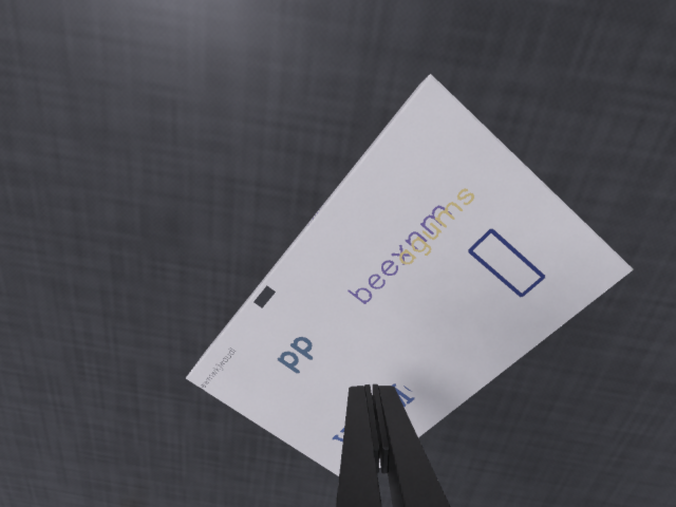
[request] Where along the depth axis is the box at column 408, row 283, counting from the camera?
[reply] 11.9 centimetres
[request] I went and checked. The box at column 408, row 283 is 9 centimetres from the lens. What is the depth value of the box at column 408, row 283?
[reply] 9 centimetres
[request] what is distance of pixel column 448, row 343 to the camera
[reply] 9.6 centimetres
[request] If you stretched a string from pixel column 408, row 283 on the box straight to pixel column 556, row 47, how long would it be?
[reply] 7.2 centimetres
